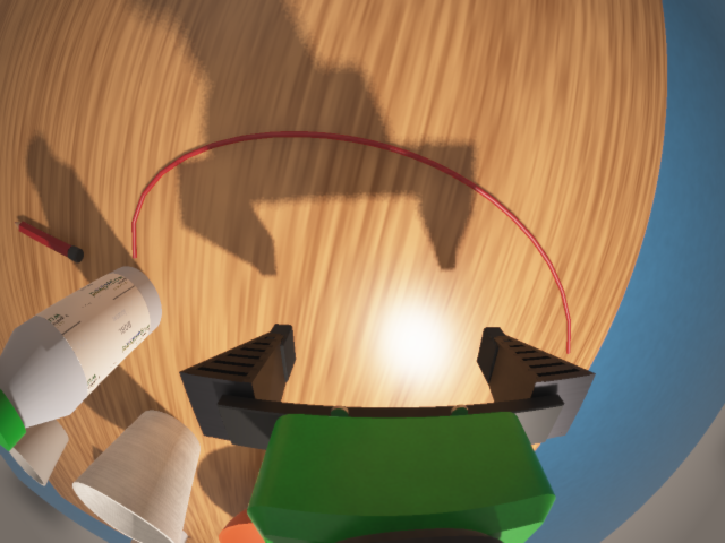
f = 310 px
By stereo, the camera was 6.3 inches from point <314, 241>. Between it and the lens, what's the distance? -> 6.3 inches
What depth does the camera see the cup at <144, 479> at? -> 5.2 inches
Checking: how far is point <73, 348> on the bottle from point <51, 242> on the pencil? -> 4.9 inches
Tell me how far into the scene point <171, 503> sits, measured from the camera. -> 5.4 inches
